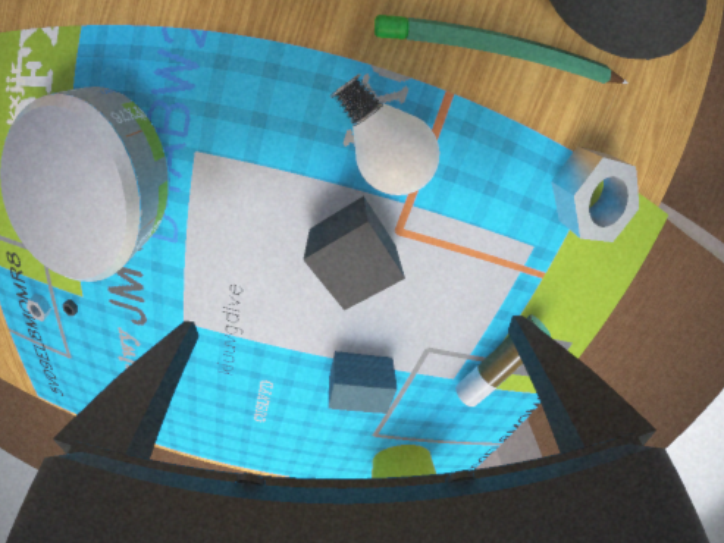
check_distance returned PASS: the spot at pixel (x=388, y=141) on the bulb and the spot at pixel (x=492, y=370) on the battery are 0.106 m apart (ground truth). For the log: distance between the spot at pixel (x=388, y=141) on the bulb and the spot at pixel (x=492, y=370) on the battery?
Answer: 0.106 m
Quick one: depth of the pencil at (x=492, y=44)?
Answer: ~0.081 m
